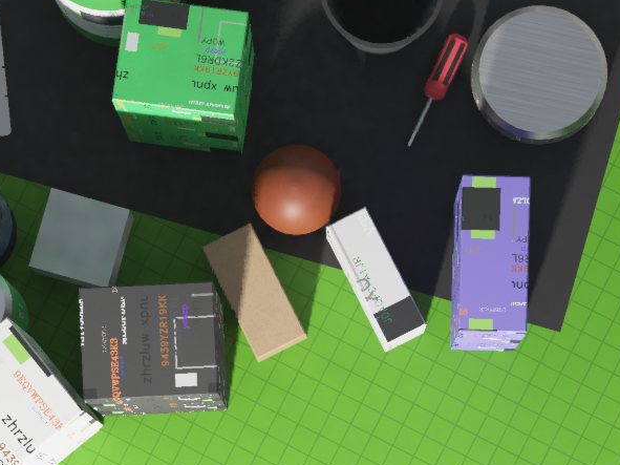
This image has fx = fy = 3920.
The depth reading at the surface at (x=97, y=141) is 8.2 ft.
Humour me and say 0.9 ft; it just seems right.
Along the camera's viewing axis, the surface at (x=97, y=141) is 8.2 ft out.
